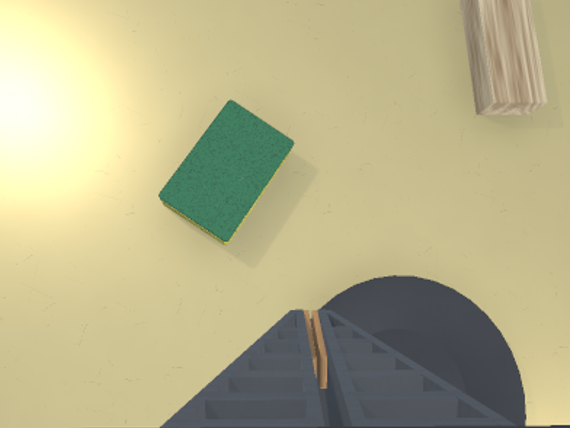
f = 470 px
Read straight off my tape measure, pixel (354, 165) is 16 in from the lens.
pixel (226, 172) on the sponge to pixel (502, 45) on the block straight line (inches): 10.7
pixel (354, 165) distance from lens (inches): 16
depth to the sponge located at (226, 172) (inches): 14.1
